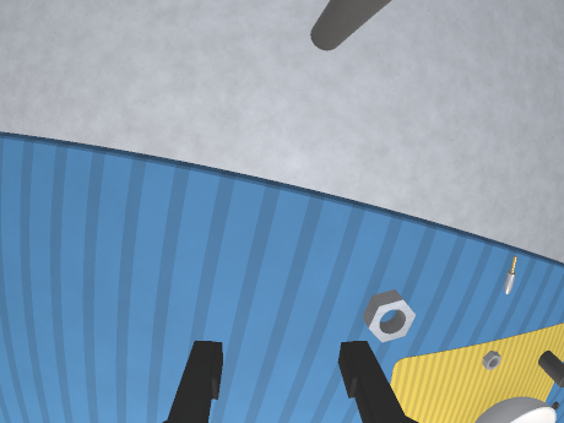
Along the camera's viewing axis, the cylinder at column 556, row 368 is 31cm out.
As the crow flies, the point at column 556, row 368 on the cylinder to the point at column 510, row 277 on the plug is 16cm.
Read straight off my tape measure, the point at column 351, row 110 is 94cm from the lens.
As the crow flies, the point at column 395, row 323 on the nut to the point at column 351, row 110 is 76cm.
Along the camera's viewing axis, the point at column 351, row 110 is 94cm out.
